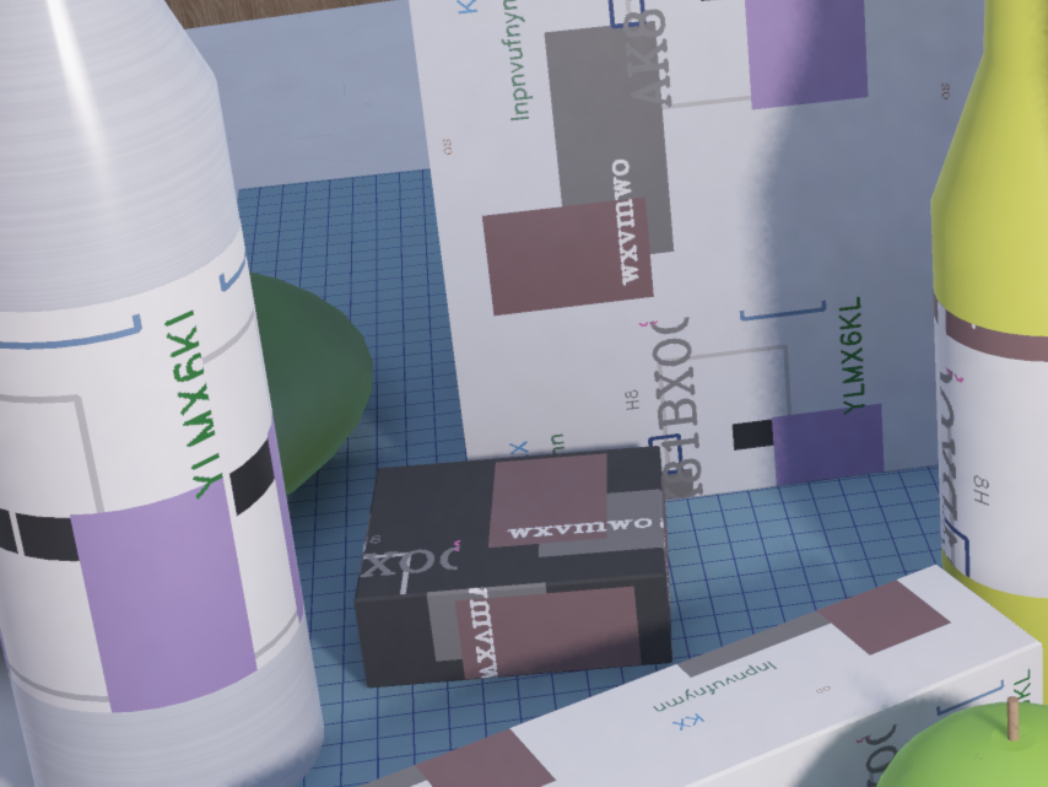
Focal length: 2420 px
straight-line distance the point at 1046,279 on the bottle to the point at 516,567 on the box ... 18 centimeters
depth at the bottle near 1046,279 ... 58 centimeters
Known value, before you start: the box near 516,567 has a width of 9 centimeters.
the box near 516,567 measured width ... 9 centimeters
